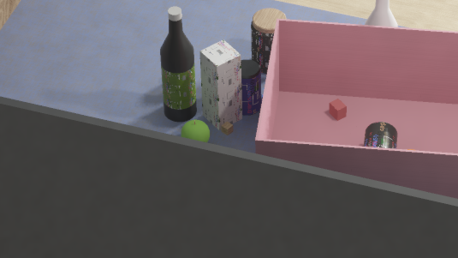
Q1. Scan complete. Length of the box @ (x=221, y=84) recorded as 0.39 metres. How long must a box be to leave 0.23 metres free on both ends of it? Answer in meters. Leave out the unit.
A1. 0.85

